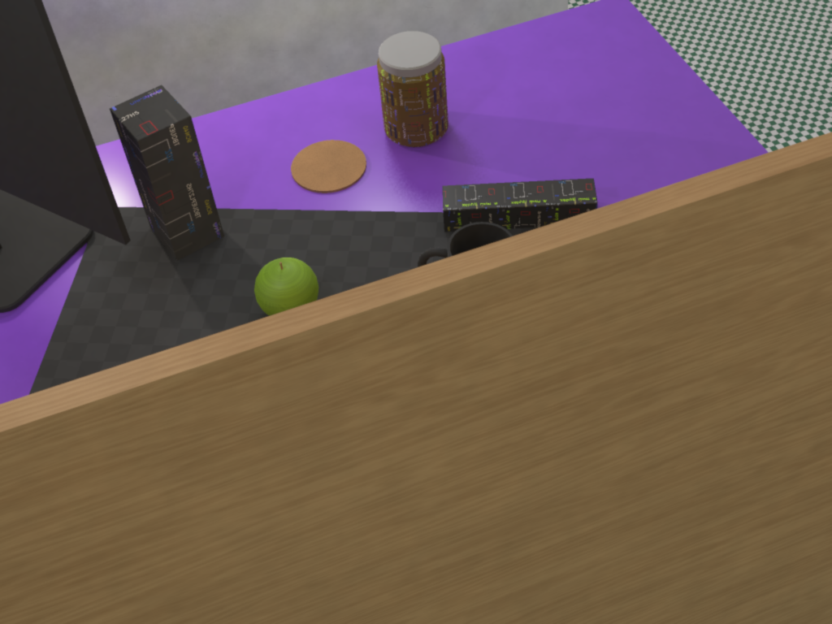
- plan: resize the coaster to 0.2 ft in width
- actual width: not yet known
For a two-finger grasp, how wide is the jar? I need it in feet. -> The true width of the jar is 0.3 ft.
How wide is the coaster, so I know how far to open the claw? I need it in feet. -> The width of the coaster is 0.3 ft.
